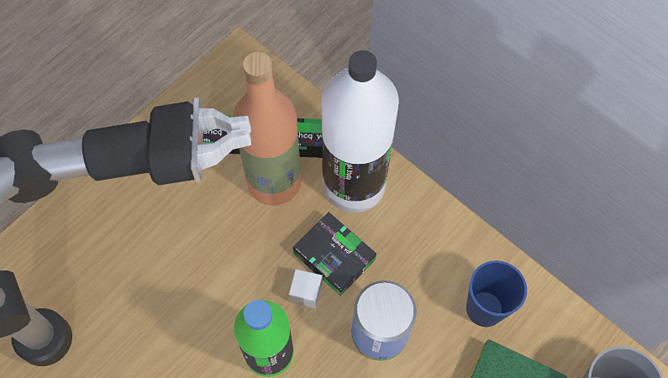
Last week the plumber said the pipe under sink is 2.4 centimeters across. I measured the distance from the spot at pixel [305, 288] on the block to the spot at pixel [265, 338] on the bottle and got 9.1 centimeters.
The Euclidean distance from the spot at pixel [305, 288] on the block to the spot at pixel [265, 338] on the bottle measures 9.1 centimeters.
